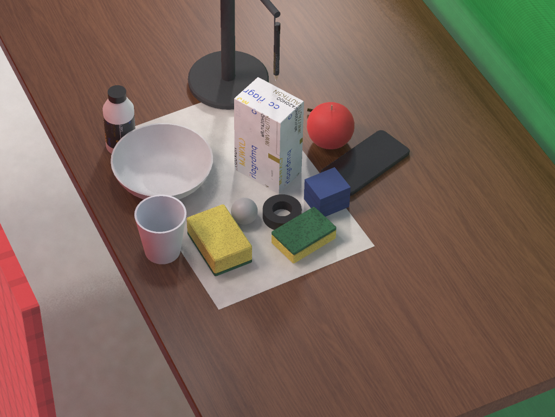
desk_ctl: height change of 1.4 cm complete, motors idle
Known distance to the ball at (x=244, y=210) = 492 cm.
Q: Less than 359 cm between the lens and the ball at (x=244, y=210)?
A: No
